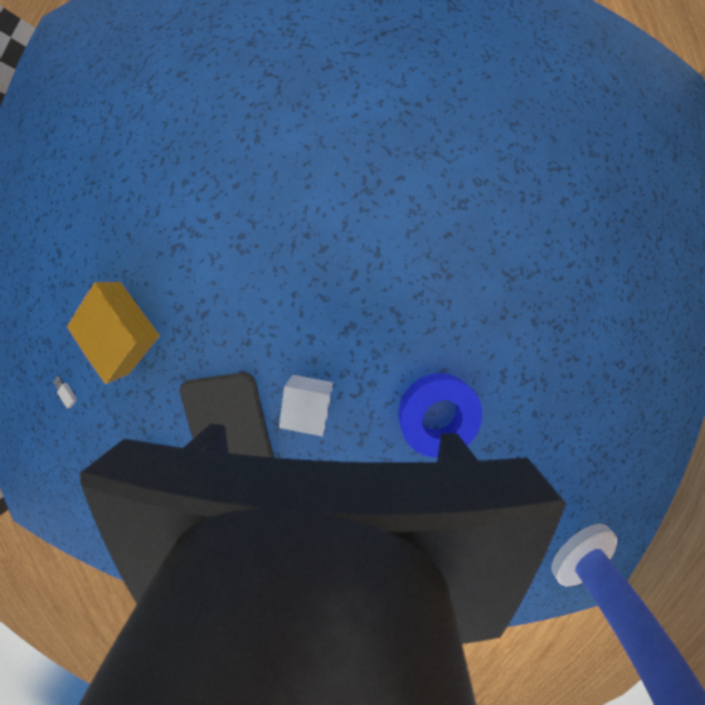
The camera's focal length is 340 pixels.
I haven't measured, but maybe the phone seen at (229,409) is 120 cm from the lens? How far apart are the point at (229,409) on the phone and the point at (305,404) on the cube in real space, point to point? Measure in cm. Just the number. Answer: 7.2
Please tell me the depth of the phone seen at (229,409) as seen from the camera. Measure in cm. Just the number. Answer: 26
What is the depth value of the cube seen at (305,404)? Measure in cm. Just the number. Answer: 23.3
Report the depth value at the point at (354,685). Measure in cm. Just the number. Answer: 2.3
